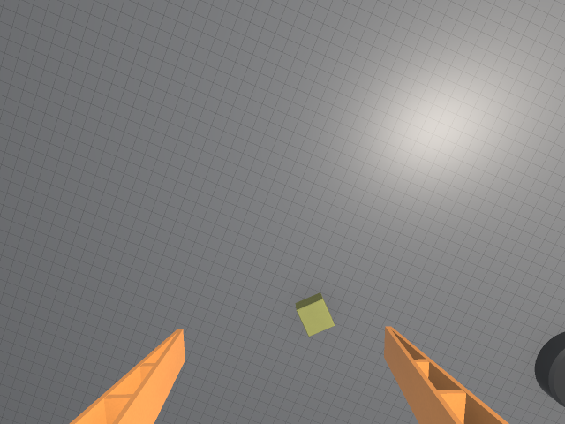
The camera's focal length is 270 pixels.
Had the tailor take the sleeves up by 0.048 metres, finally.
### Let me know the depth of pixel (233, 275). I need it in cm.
31.1 cm

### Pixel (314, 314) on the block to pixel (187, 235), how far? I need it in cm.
16.4 cm

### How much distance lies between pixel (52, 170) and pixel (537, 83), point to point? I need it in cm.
52.2 cm

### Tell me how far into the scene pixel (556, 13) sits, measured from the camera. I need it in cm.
27.9 cm

